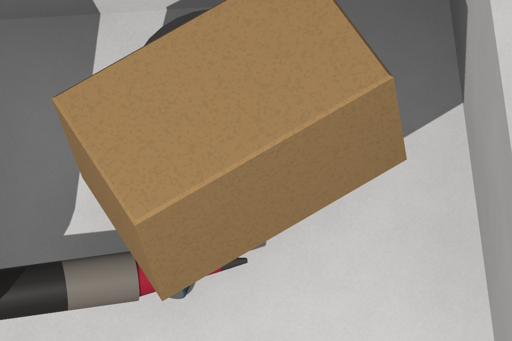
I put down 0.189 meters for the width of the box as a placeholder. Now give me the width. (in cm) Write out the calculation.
Distance from the camera: about 62.5 cm
Endpoints: (99, 203), (370, 46)
Apparent span = sqrt((370 - 99)^2 + (203 - 46)^2) = 313 px
Focal length: about 2500 px
Real span = distance from the camera * apparent span / focal length = 62.5 * 313 / 2500 = 7.8 cm
